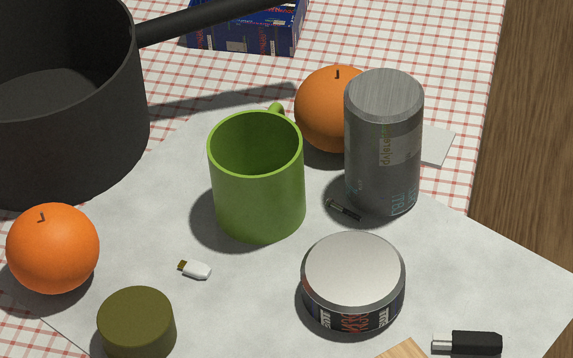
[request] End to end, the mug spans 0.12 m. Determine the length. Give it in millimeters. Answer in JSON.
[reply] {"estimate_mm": 120}
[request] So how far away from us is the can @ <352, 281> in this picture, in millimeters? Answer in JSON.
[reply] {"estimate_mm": 905}
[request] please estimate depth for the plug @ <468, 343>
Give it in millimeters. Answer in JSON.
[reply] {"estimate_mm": 884}
